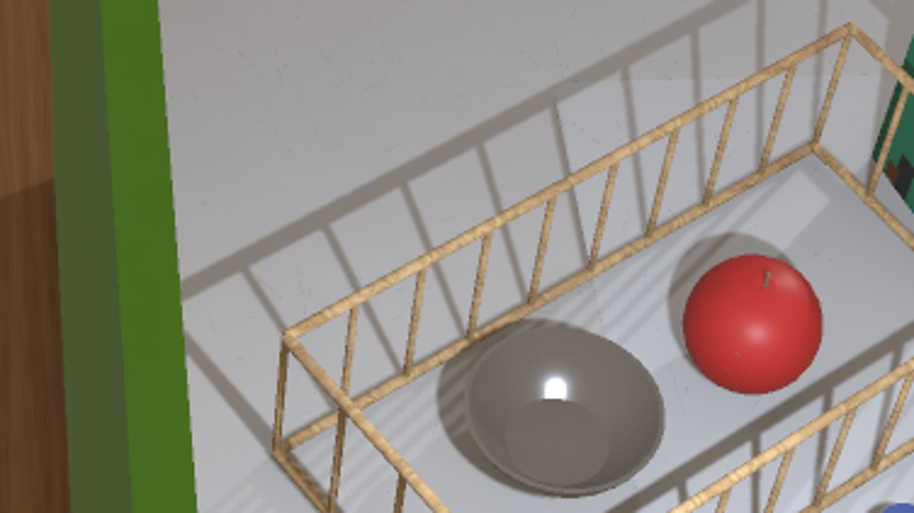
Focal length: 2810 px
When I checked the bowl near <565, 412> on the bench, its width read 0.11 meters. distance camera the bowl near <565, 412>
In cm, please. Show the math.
Physical size = 11.0 cm (from the question)
Endpoints: (465, 413), (664, 413)
Size in pixels = 664 − 465 = 199 px
Distance from the camera = focal length × physical size / size in pixels = 2810 × 11.0 / 199 = 155.3 cm
